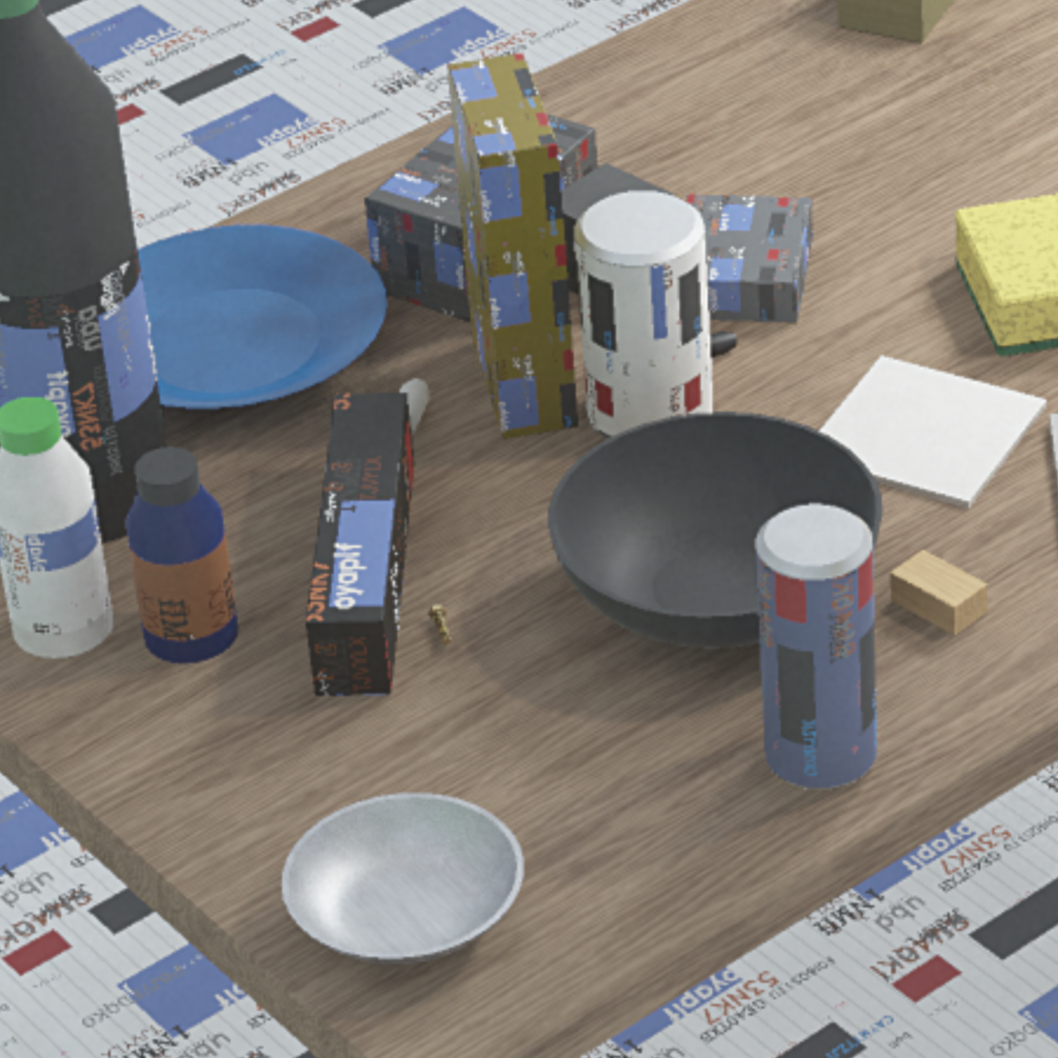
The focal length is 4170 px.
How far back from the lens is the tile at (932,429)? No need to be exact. Approximately 7 feet
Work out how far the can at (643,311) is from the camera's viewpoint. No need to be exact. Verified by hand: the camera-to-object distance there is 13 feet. 13 feet
